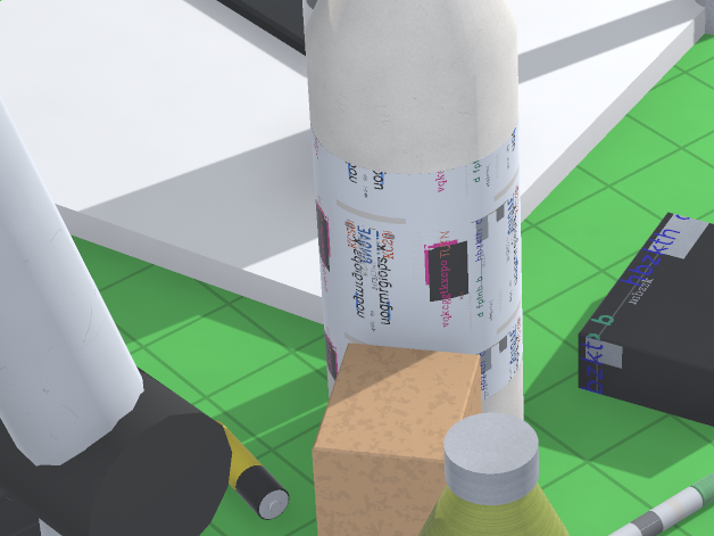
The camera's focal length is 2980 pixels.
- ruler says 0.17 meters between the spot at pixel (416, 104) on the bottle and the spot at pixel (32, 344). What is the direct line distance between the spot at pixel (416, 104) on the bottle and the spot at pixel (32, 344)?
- The distance from the spot at pixel (416, 104) on the bottle to the spot at pixel (32, 344) is 0.17 meters.
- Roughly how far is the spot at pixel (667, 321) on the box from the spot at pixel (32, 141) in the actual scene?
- The 3D distance between the spot at pixel (667, 321) on the box and the spot at pixel (32, 141) comes to 0.307 meters.
